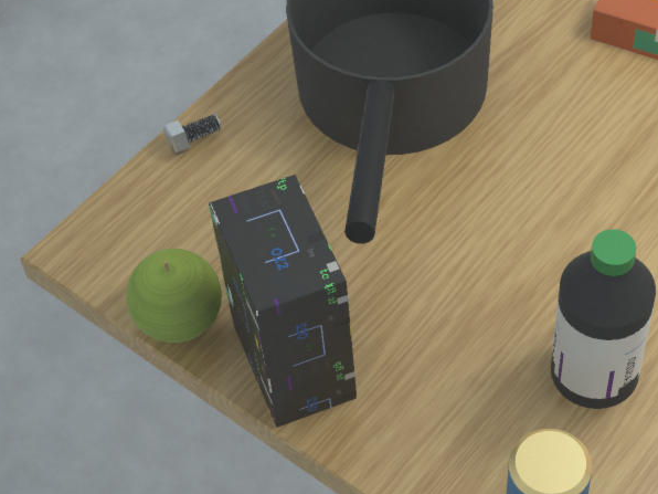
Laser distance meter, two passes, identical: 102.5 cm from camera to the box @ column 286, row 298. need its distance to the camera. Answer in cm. 102.5 cm
